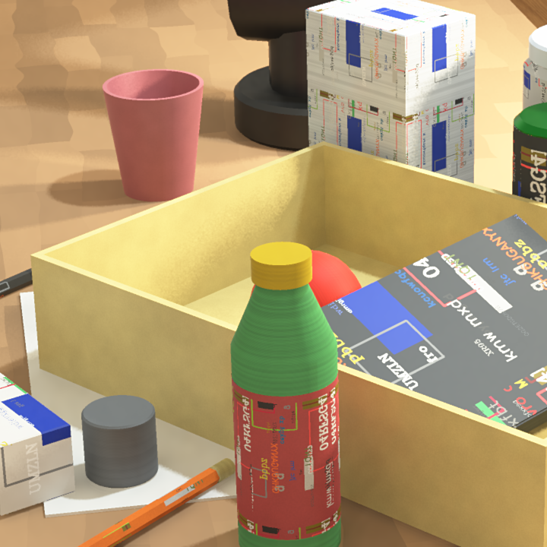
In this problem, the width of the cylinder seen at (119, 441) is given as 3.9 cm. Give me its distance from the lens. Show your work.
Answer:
Actual span ≈ 3.9 cm (as stated)
Edge pixels: (83, 443), (155, 439)
Apparent span = √((155 − 83)² + (443 − 439)²) = 72 px
Focal length ≈ 2100 px
Depth = focal length × actual span ÷ apparent span = 2100 × 3.9 ÷ 72 = 113.8 cm
